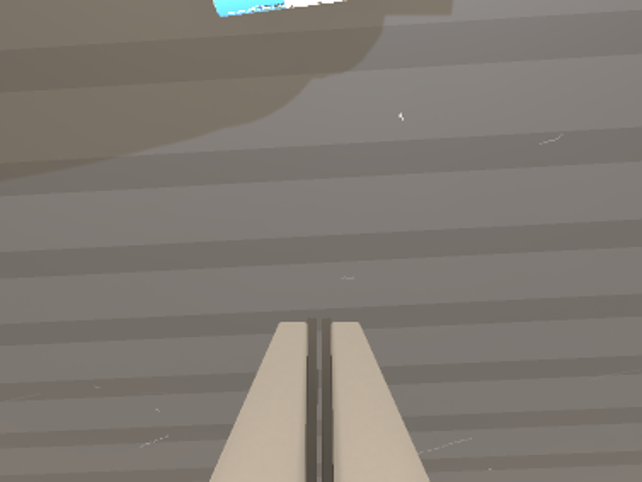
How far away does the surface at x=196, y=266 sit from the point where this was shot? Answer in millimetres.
around 287 mm
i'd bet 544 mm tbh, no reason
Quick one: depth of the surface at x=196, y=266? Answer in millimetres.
around 287 mm
